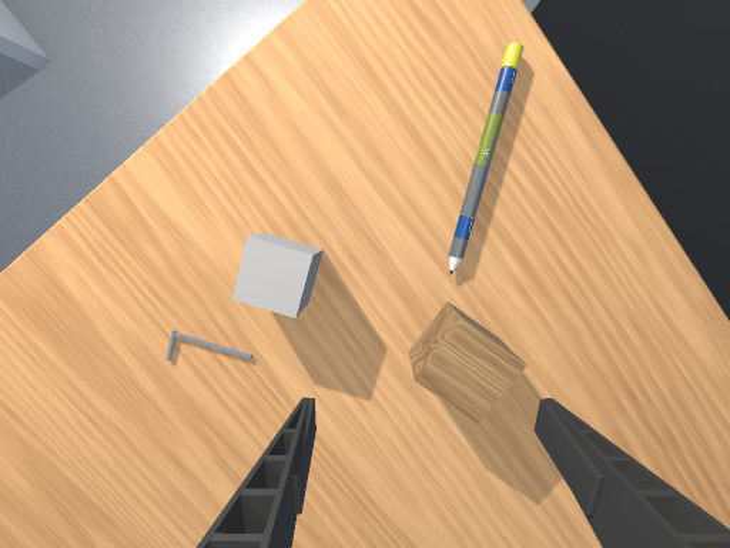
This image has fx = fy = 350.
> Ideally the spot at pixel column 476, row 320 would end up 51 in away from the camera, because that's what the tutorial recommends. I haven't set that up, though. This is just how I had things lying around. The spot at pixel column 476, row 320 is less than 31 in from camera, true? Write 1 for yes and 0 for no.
1
